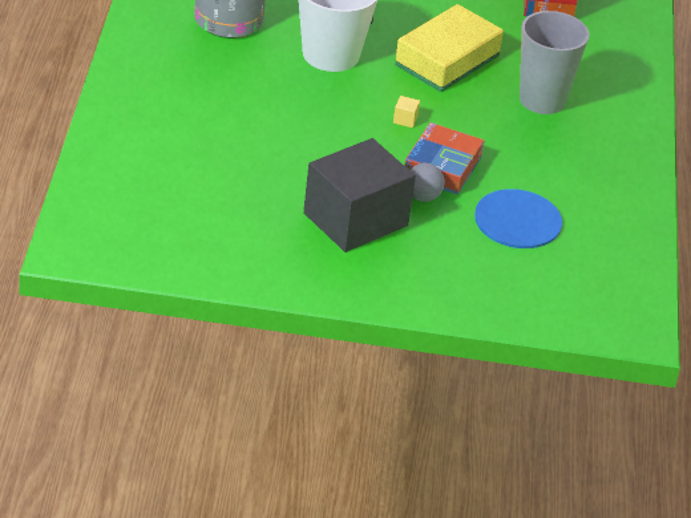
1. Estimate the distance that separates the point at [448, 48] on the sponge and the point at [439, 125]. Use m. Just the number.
0.13
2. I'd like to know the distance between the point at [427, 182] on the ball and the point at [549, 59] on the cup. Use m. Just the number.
0.22
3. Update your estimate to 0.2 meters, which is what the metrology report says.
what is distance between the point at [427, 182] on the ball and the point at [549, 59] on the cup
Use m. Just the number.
0.2
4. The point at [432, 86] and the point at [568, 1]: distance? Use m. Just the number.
0.2
